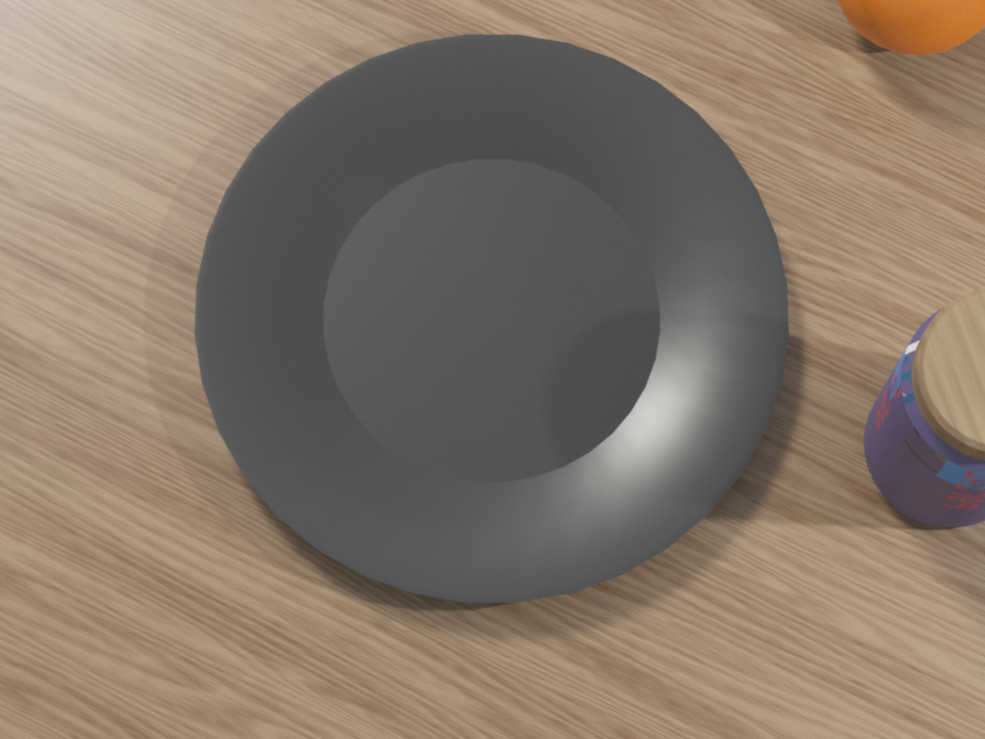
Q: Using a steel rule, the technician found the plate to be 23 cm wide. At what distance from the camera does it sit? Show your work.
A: Actual size ≈ 23.0 cm, as given
Opposite edges: (195, 318), (787, 318)
Size in the image = 787 − 195 = 592 px
Focal length ≈ 2490 px
Distance from the camera = focal length × actual size ÷ size in the image = 2490 × 23.0 ÷ 592 = 96.7 cm
